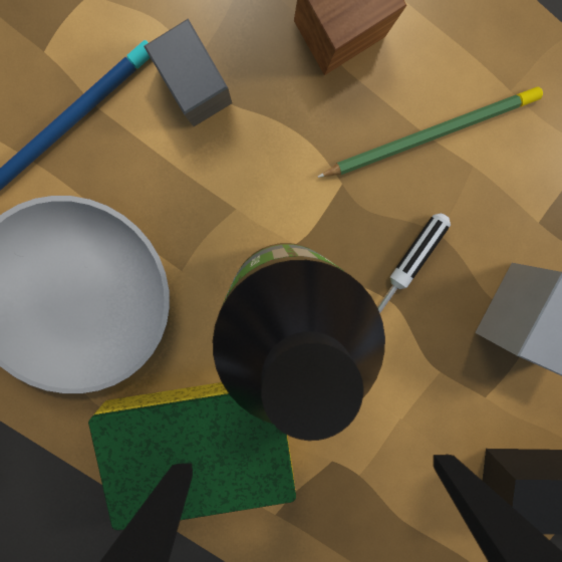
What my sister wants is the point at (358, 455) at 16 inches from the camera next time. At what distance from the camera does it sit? 12 inches
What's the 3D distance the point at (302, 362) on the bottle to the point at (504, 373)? 8.9 inches
